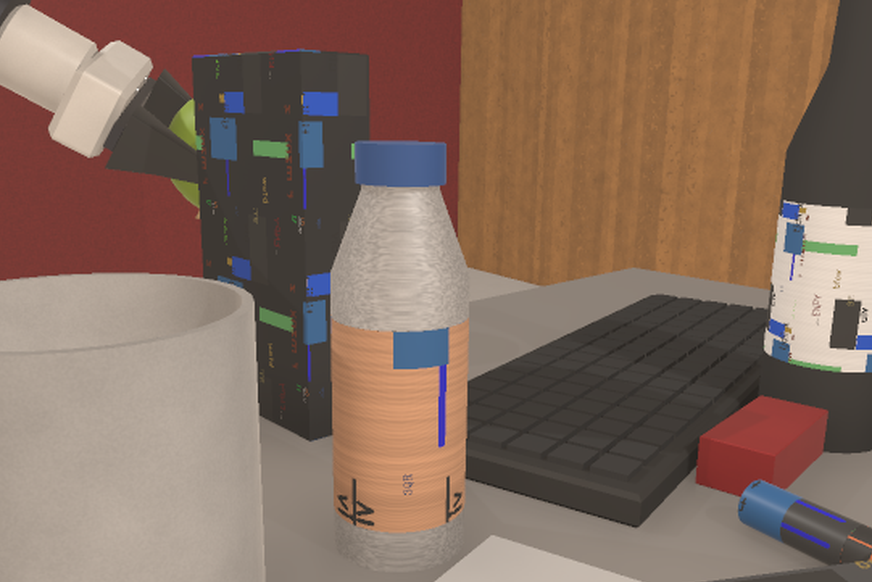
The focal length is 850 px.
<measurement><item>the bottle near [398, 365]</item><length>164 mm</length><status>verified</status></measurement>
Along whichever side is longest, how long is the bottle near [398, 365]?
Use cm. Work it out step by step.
Physical size = 16.4 cm (given)
Answer: 16.4 cm
